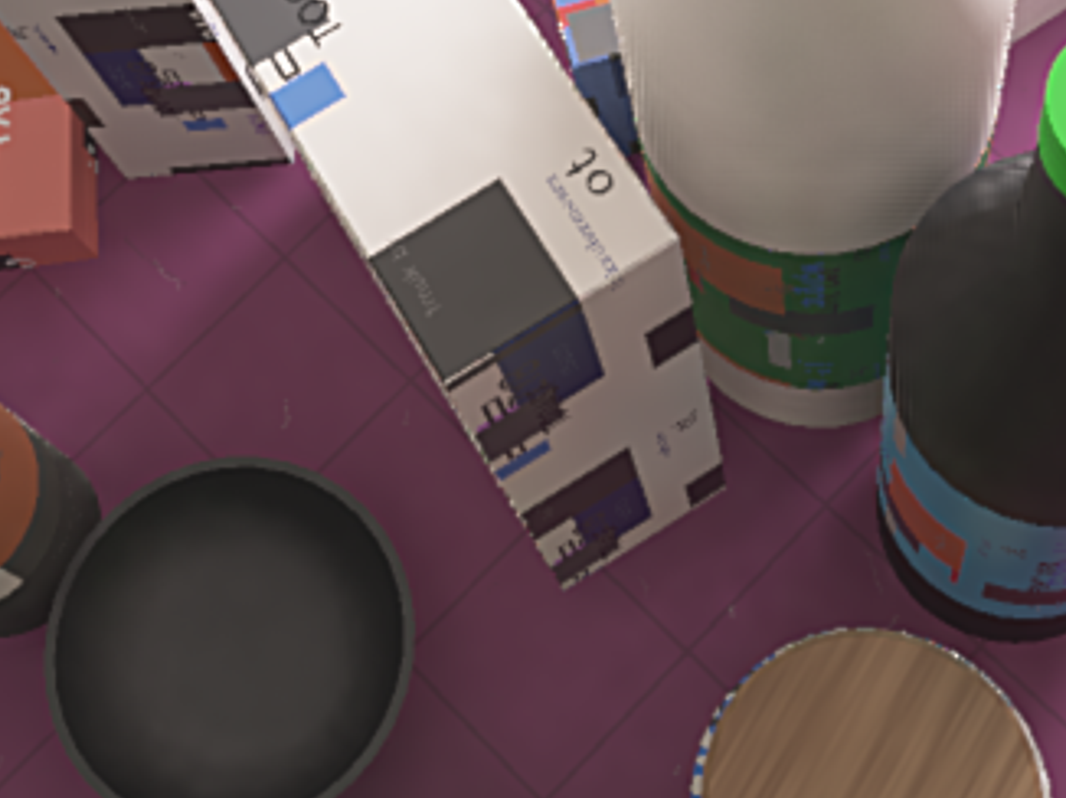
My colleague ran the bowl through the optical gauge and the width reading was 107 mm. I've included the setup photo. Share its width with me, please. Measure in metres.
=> 0.107 meters
